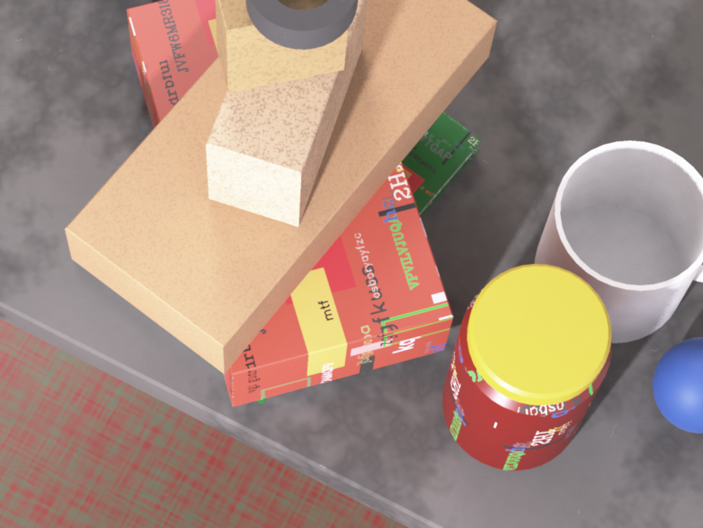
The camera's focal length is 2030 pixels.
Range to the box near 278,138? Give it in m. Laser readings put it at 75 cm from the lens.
0.75 meters
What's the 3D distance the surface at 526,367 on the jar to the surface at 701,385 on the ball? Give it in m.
0.1 meters
